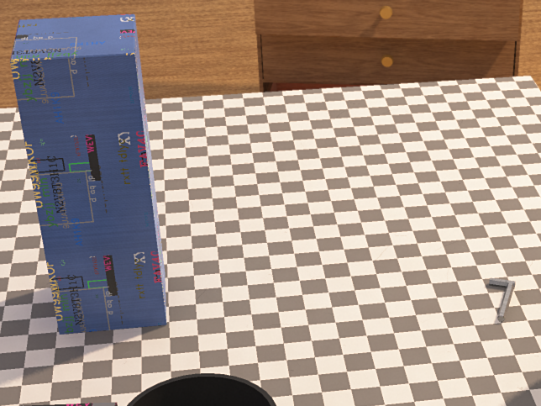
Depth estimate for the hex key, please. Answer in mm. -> 890
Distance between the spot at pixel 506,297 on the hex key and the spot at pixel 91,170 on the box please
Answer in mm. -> 309
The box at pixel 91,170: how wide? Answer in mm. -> 77
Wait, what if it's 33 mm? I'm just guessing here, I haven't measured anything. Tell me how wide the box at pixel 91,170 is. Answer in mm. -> 77
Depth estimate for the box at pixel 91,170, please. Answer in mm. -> 786
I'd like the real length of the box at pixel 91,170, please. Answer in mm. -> 216
